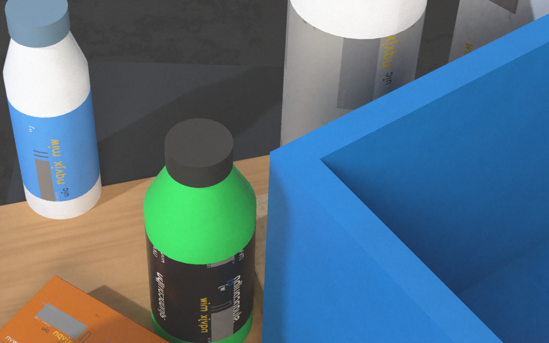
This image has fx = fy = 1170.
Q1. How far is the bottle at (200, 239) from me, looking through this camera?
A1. roughly 52.2 cm

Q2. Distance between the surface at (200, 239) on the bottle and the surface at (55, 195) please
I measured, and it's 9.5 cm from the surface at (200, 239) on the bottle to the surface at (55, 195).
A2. 9.5 cm

